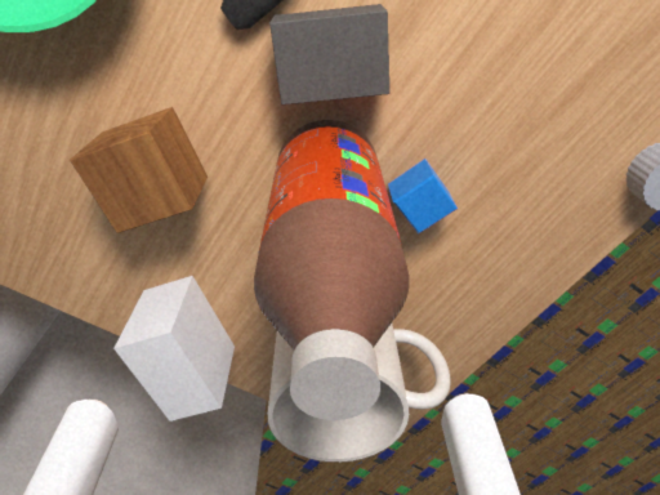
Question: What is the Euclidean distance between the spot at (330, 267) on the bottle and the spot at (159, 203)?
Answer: 14.2 cm

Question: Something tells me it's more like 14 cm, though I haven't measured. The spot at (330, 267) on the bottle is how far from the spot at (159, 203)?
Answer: 14.2 cm

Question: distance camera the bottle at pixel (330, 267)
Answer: 18.3 cm

